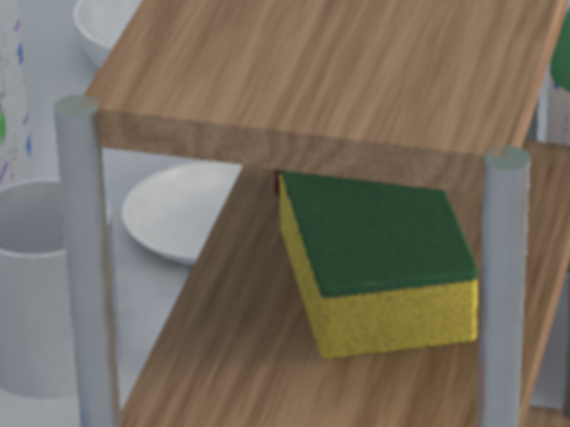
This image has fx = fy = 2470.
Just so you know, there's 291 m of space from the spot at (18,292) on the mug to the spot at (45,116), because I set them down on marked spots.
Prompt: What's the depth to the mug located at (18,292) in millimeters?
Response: 1268 mm

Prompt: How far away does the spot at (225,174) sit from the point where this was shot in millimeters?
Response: 1456 mm

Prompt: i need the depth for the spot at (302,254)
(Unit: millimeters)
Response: 1056 mm

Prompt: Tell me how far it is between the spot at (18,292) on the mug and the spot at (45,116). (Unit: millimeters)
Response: Roughly 291 mm. The 291 m figure must have the wrong number or unit.

